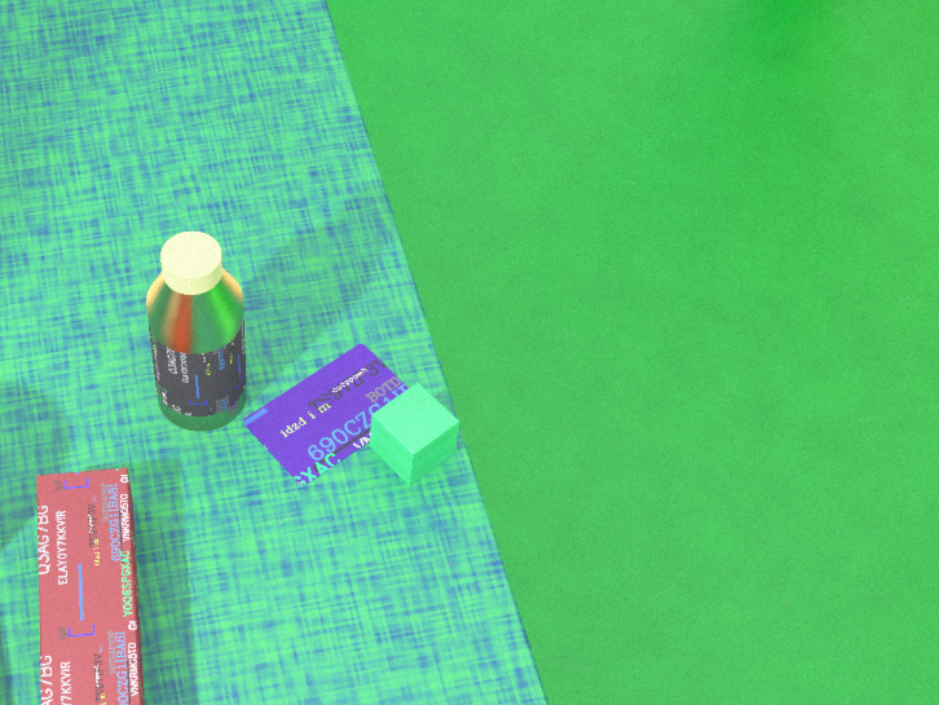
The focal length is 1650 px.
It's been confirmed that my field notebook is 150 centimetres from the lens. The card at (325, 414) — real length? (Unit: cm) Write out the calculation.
Depth ≈ 90.4 cm
Endpoints: (271, 453), (392, 373)
Size in pixels = sqrt((392 - 271)^2 + (453 - 373)^2) = 145 px
Actual size = depth * size in pixels / focal length = 90.4 * 145 / 1650 = 7.9 cm
